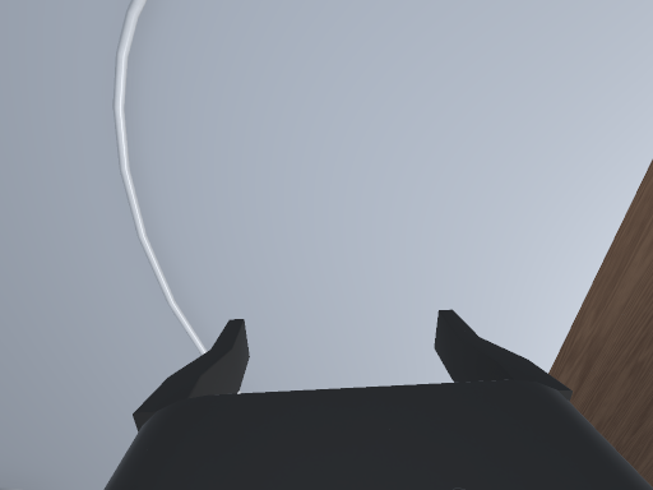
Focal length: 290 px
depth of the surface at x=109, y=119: 14.2 centimetres
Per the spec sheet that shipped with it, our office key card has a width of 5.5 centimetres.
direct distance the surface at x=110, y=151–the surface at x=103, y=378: 15.7 centimetres
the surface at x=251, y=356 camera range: 19.9 centimetres
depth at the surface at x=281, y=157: 15.2 centimetres
